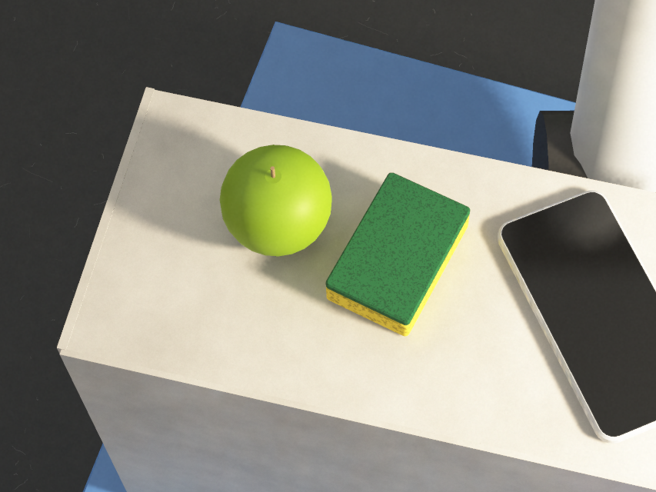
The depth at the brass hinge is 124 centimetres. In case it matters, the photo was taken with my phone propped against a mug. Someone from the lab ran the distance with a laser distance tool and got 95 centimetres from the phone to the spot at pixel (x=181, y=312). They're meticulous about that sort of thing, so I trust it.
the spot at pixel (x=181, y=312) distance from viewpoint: 95 centimetres
